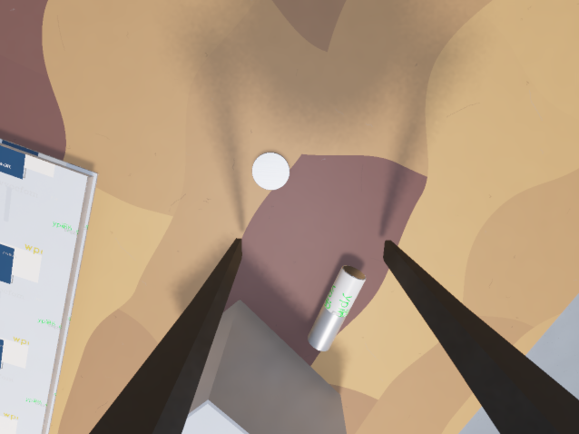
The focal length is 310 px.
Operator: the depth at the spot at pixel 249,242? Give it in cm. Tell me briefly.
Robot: About 17.6 centimetres.
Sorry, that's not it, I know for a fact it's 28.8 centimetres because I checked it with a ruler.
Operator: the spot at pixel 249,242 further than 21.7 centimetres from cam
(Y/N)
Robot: Y
